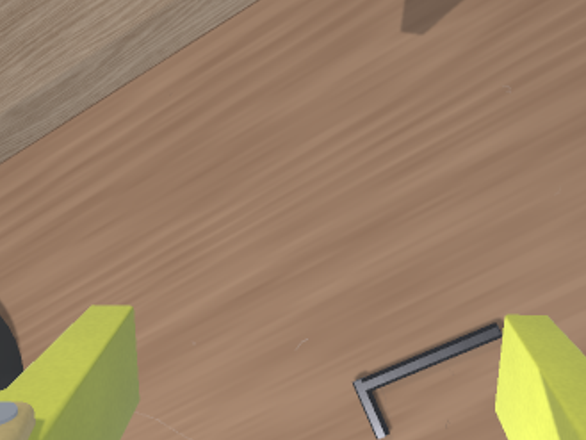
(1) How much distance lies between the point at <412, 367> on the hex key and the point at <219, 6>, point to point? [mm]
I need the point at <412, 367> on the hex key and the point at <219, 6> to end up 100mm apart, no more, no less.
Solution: 1144mm.
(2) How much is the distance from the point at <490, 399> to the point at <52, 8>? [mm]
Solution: 1389mm.
